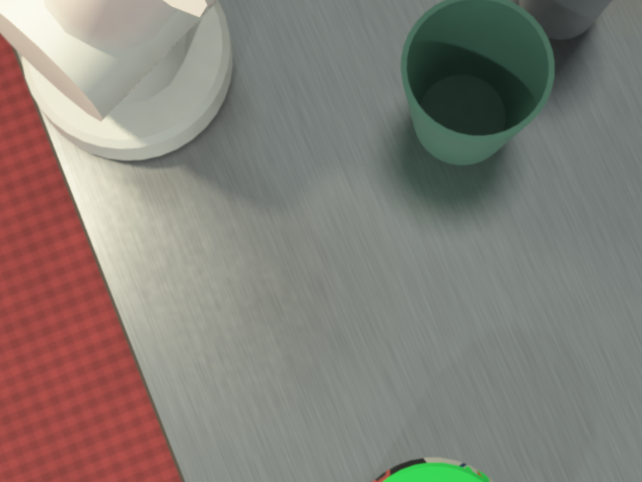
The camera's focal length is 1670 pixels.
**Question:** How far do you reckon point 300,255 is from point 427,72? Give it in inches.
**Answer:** 4.8

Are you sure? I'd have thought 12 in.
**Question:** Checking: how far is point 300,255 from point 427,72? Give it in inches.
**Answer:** 4.8

